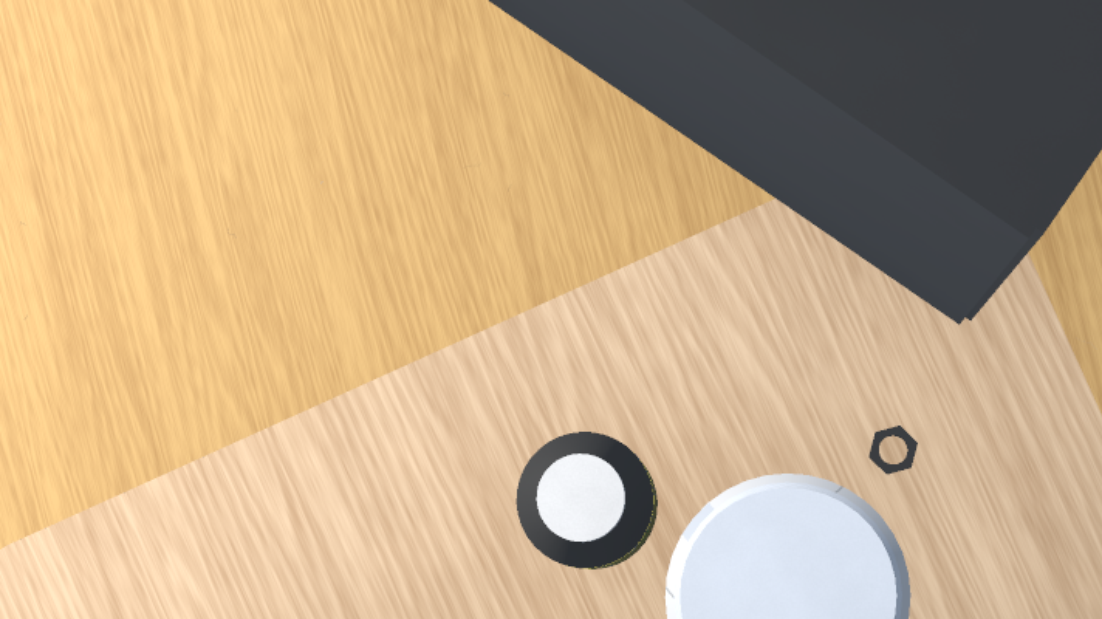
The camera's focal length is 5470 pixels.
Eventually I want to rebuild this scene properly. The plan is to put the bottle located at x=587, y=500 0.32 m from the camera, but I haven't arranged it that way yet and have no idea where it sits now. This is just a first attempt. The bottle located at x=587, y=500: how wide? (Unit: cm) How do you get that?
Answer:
Distance ≈ 189.7 cm
Edges: (517, 500), (657, 500)
Apparent size = 657 - 517 = 140 px
Actual size = distance * apparent size / focal length = 189.7 * 140 / 5470 = 4.9 cm
